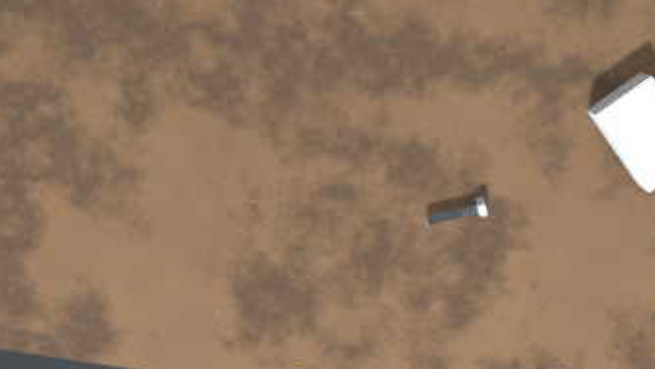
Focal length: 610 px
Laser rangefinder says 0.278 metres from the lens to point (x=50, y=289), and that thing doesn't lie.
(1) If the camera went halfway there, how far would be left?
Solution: That would be 0.139 metres.
